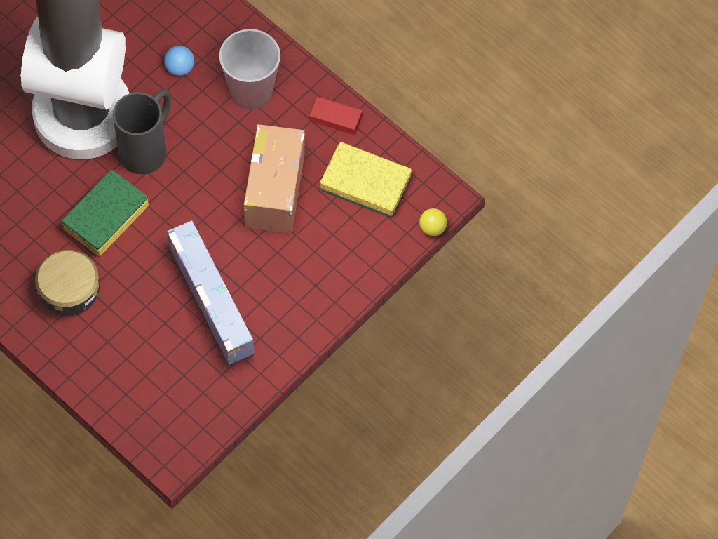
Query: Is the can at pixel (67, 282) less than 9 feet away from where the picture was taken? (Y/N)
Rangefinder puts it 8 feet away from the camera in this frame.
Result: Y
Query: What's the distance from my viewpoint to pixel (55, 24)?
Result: roughly 8 feet
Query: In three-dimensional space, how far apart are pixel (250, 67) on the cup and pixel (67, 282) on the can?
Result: roughly 1 foot
